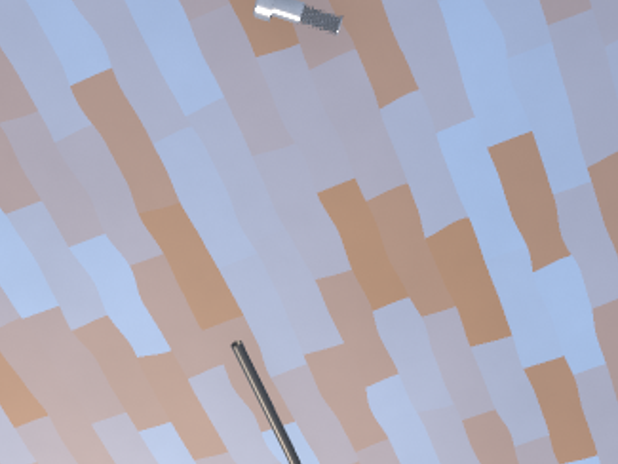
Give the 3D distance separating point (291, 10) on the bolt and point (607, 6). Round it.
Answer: 11 cm
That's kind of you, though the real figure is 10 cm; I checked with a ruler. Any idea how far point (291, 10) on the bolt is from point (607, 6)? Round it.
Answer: 10 cm
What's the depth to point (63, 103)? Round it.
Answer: 30 cm
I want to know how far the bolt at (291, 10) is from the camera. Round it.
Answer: 27 cm
